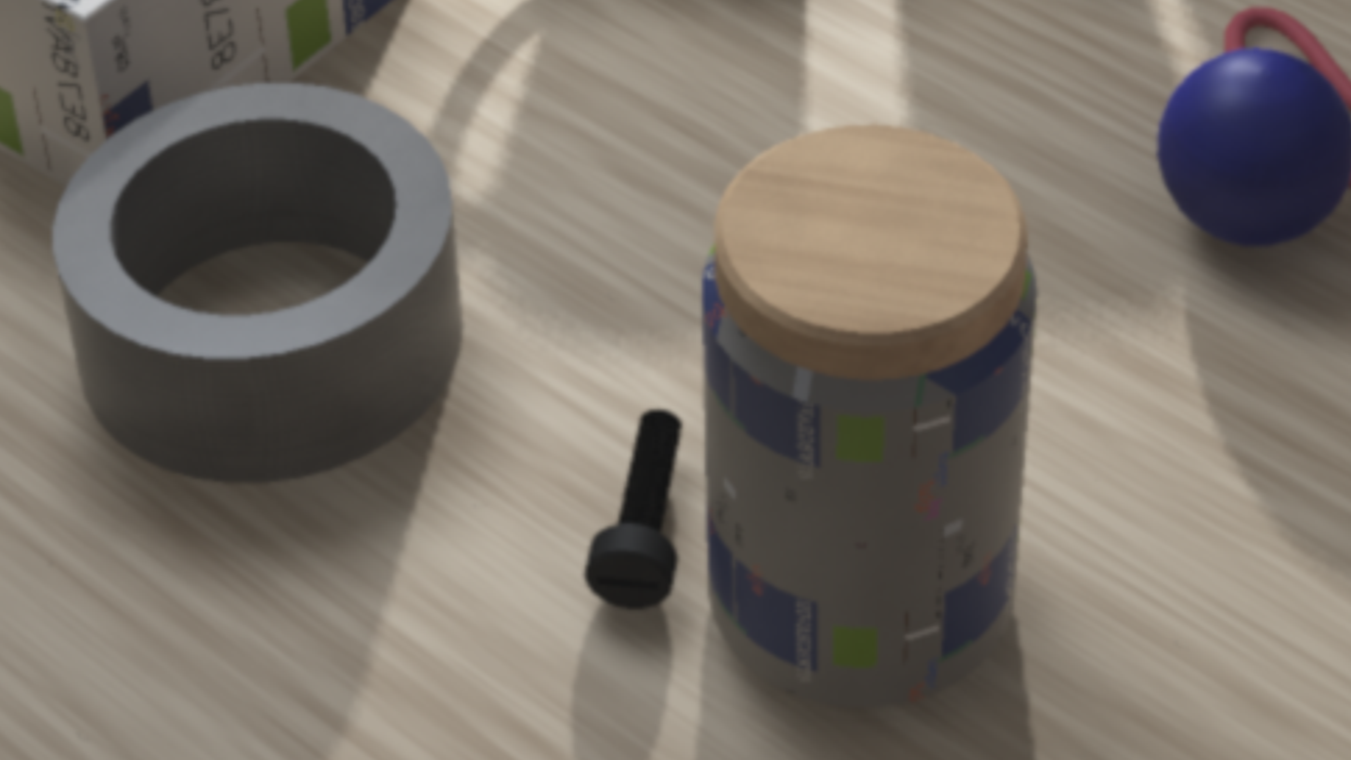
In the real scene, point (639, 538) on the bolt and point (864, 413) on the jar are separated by 11.2 centimetres, point to point.
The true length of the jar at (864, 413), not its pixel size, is 14.5 centimetres.
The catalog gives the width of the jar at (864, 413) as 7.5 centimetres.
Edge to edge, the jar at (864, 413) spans 7.5 centimetres.
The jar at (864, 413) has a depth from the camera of 70.3 centimetres.
